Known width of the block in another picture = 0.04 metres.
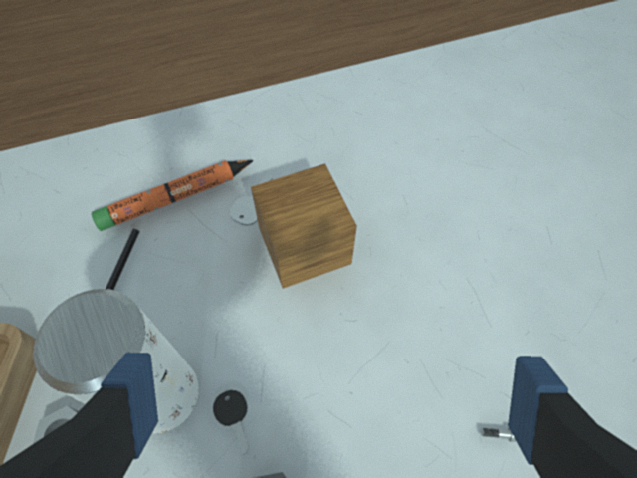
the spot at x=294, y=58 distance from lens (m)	1.8
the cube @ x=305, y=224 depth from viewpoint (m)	0.35
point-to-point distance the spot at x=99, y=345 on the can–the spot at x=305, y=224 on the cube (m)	0.16
